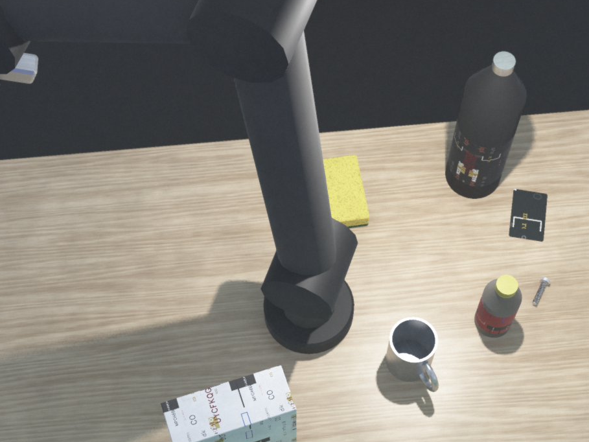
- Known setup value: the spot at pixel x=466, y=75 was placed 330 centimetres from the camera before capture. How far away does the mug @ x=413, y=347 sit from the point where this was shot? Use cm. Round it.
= 198
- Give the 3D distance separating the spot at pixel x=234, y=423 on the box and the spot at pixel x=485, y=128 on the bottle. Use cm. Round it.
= 66
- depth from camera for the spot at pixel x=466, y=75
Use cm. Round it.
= 330
